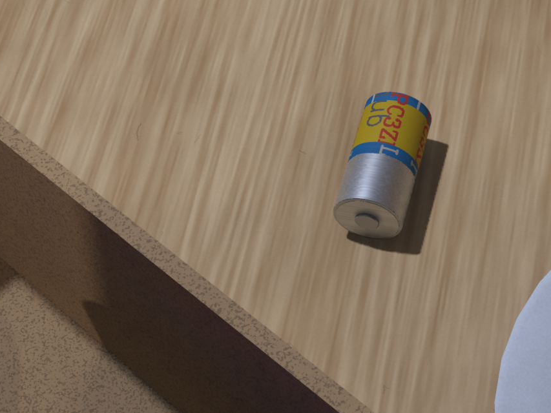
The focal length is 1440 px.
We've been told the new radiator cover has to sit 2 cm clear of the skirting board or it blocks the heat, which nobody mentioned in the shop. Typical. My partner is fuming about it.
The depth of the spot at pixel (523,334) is 47.6 cm.
